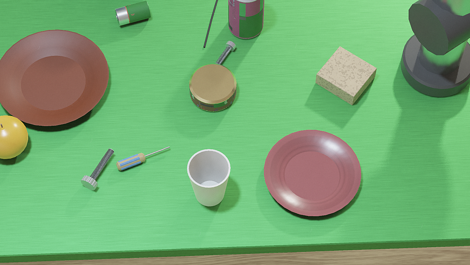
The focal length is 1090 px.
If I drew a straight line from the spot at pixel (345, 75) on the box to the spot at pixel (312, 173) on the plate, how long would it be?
About 0.2 m
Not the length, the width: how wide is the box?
About 0.09 m
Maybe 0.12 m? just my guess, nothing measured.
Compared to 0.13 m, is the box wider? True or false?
False
